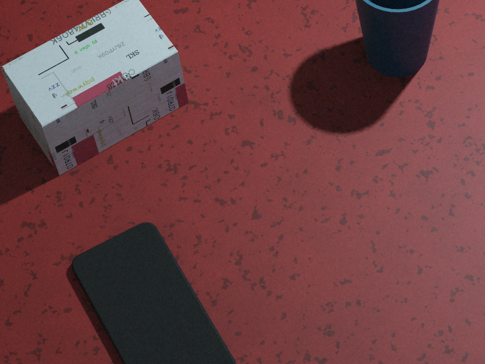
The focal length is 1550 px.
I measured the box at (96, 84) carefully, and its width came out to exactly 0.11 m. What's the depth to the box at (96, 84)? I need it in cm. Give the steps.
Actual span = 11.0 cm (your figure)
Edges: (25, 123), (170, 41)
Span in pixels = √((170 − 25)² + (123 − 41)²) = 167 px
Depth = focal length × actual span / span in pixels = 1550 × 11.0 / 167 = 102.1 cm
